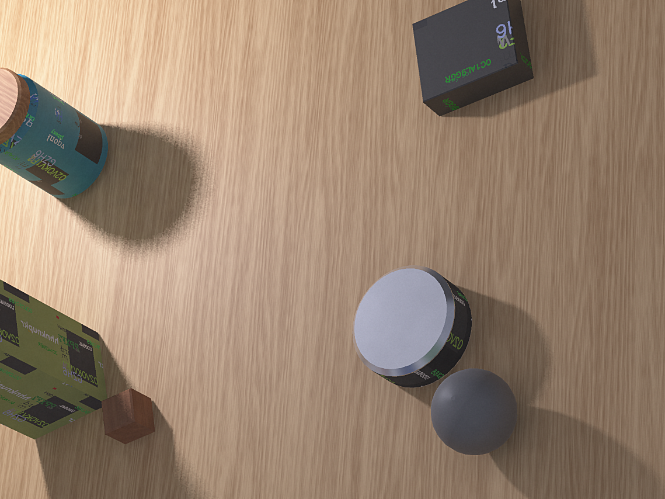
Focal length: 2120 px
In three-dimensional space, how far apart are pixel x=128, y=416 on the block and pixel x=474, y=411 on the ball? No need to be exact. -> 0.3 meters
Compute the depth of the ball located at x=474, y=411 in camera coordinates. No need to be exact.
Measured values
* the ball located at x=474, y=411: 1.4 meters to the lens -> 1.4 meters
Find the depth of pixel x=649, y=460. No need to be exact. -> 1.4 meters
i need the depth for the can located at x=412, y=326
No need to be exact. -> 1.5 meters
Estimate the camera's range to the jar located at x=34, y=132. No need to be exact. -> 1.7 meters
